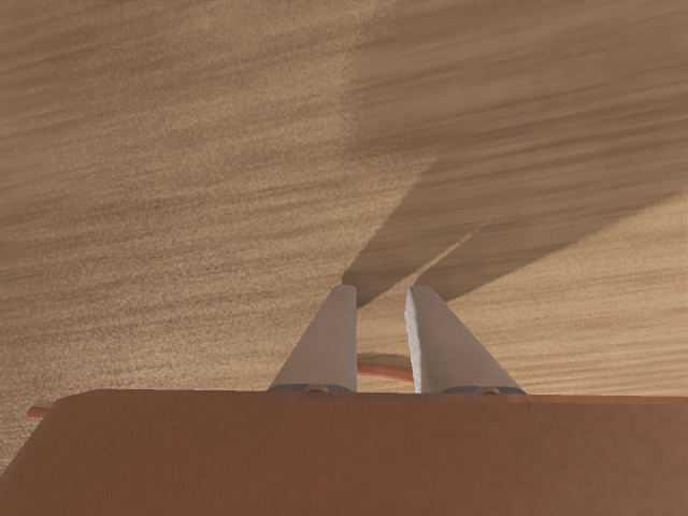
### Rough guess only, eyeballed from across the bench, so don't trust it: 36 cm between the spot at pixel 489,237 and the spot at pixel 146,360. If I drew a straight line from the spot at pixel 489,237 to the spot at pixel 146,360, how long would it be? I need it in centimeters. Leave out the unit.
13.9

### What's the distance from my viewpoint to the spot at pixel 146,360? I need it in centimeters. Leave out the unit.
14.5

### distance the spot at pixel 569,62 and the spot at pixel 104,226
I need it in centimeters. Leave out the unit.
13.2

